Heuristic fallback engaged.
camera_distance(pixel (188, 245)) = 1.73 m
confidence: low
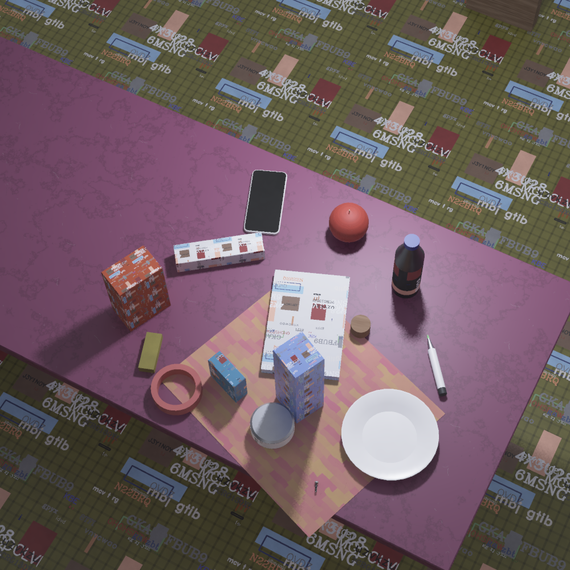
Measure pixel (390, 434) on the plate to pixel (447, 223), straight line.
1.15 m
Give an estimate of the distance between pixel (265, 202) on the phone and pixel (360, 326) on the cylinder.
0.36 m
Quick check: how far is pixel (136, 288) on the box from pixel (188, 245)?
0.21 m
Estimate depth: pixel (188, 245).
2.45 m
